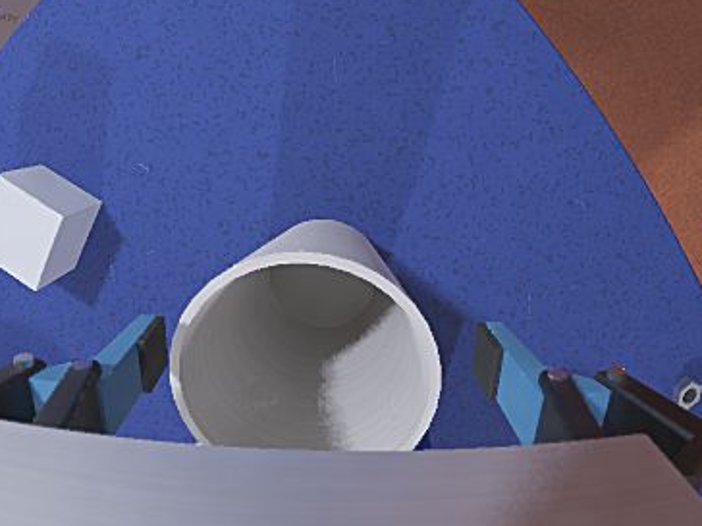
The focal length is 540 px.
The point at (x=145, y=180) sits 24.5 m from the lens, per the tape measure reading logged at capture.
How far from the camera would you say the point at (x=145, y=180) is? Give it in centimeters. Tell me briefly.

Roughly 24.5 cm. The 24.5 m figure must have the wrong number or unit.

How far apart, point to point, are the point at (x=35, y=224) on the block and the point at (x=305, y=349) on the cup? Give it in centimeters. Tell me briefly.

My estimate is 13.5 cm.

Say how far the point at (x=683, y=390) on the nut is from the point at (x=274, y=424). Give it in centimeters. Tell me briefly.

I get 23.7 cm.

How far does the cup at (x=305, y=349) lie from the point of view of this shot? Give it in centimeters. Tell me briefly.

Approximately 24 cm.

